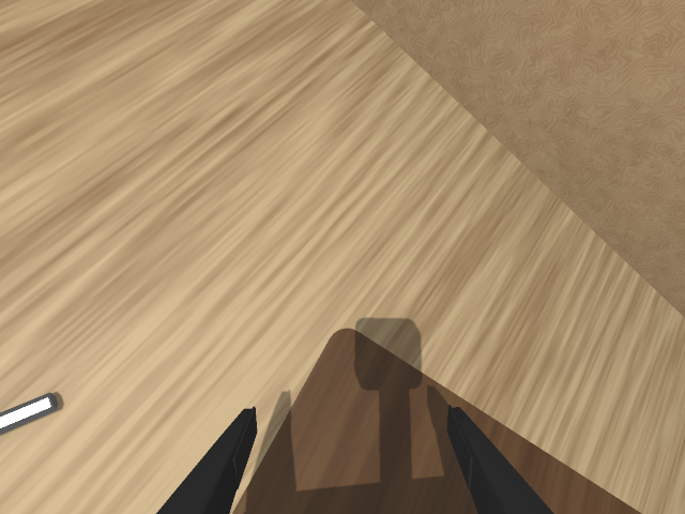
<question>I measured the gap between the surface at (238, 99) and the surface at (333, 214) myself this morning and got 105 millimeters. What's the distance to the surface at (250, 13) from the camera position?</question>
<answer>291 millimeters.</answer>
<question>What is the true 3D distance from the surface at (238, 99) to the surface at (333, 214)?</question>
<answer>105 millimeters.</answer>
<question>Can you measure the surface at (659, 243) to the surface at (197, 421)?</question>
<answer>651 millimeters.</answer>
